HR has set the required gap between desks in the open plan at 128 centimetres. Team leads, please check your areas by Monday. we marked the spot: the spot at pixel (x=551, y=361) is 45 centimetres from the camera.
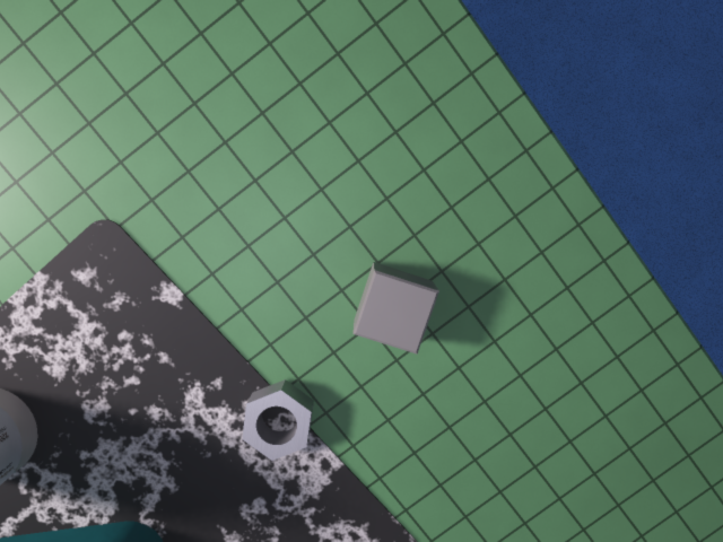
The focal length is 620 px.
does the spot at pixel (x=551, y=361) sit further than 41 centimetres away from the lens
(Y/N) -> Y
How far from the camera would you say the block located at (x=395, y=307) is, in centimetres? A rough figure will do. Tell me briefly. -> Depth: 40 centimetres.
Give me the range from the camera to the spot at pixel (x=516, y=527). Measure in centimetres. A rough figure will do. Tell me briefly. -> That's 47 centimetres.
